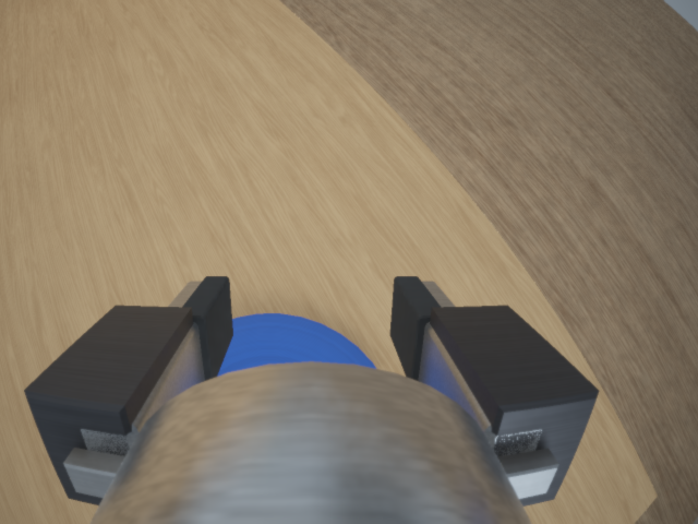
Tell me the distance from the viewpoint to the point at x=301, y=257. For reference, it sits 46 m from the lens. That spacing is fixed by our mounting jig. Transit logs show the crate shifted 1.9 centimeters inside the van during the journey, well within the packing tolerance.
46 m can't be right. It looks like about 46.5 centimeters.
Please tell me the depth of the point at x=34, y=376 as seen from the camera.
38.1 centimeters
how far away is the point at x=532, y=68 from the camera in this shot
178.4 centimeters
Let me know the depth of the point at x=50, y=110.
54.7 centimeters
